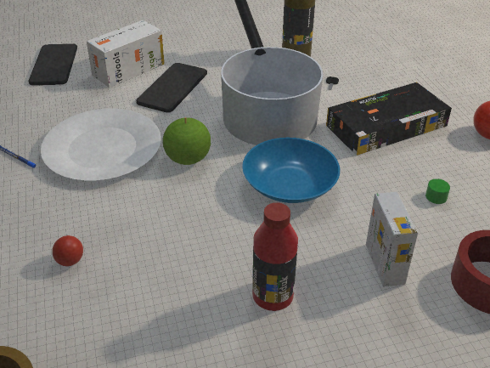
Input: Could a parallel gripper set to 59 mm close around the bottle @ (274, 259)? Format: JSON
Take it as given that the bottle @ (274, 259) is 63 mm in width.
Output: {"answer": false}
